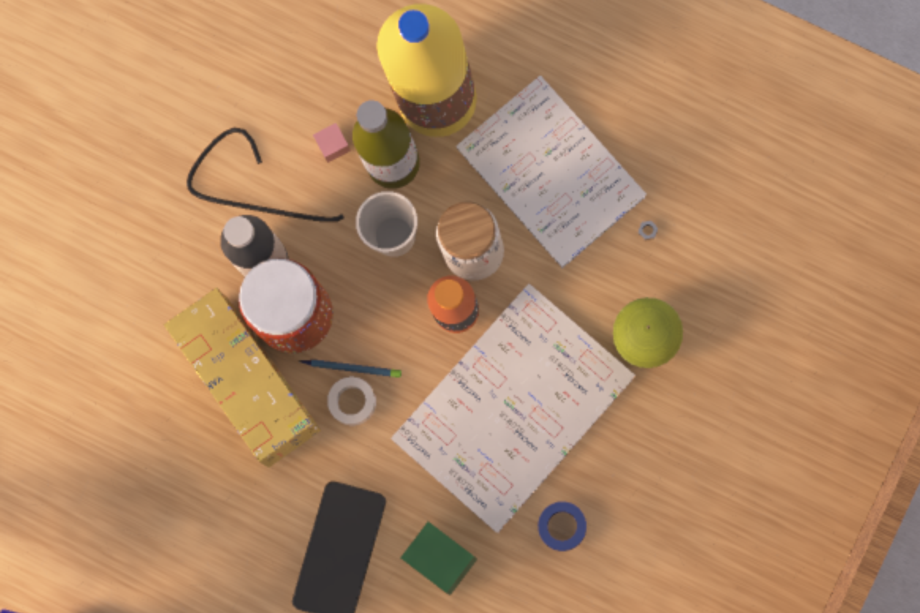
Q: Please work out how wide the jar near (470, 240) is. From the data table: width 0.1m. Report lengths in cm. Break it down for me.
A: Physical span ≈ 10.0 cm (given)
So the width is 10.0 cm.
